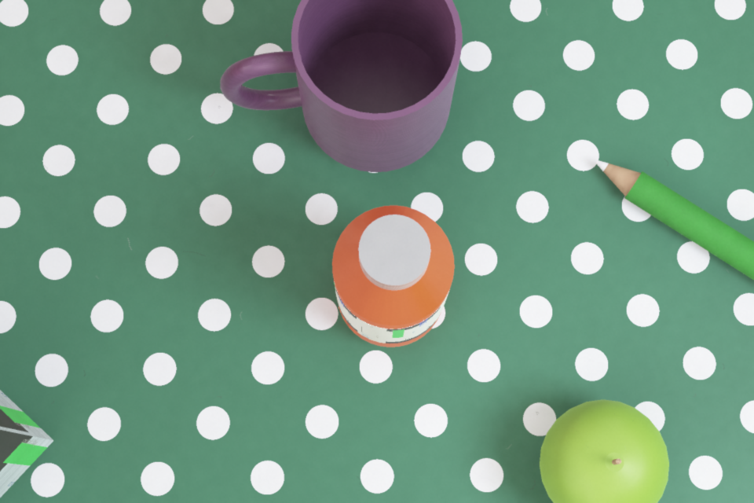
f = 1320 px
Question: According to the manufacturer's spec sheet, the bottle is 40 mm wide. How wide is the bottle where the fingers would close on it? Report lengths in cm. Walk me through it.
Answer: Real span ≈ 4.0 cm (as stated)
No estimate is needed, so the answer is 4.0 cm.
